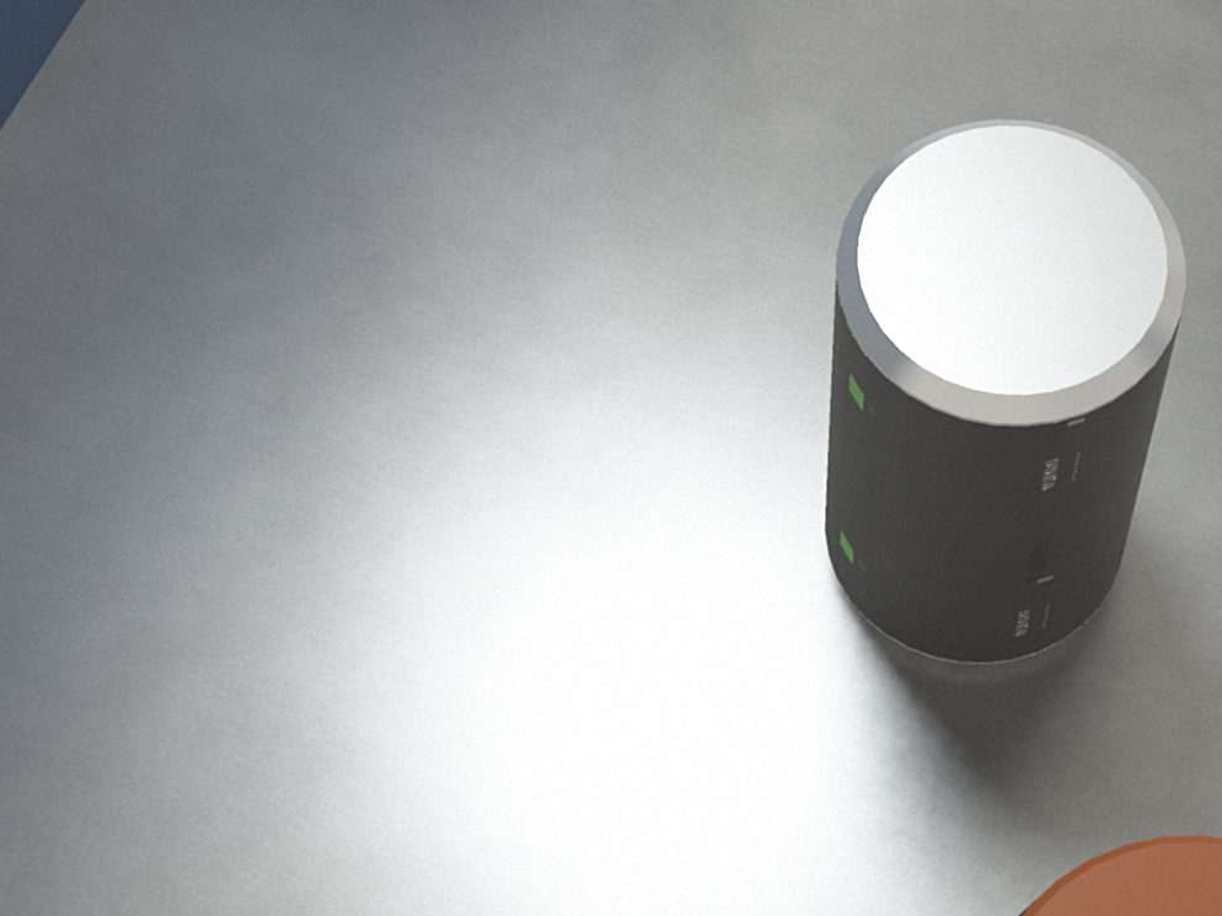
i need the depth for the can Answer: roughly 23.8 in
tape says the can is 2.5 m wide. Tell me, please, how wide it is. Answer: It looks closer to 2.5 in, so I'd double-check that 2.5 m.
